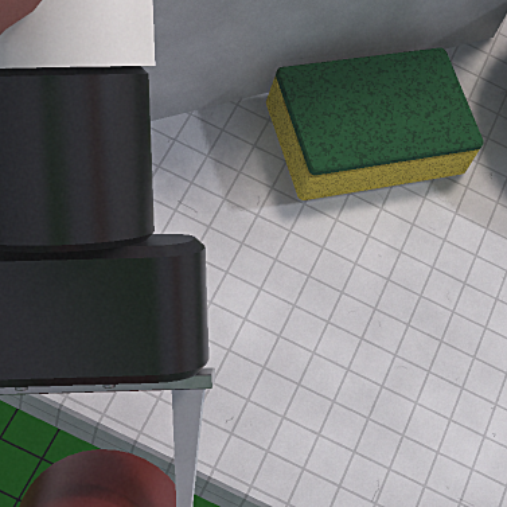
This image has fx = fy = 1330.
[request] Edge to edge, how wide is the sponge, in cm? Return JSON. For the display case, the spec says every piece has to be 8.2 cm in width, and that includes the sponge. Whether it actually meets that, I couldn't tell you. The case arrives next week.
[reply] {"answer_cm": 7.8}
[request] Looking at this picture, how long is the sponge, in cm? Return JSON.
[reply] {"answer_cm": 11.6}
